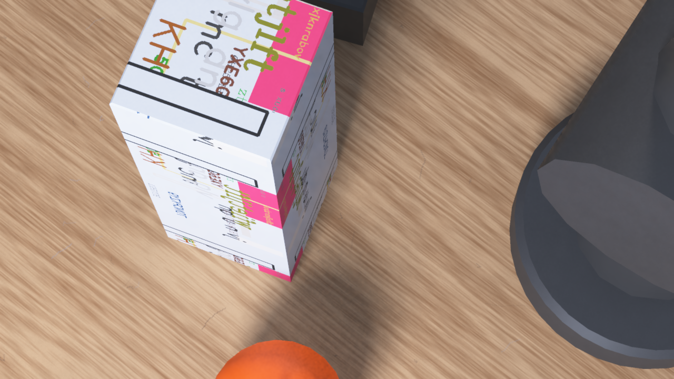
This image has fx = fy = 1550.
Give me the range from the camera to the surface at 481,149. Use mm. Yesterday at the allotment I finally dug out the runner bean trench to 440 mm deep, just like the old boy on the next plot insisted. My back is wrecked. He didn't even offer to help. 841 mm
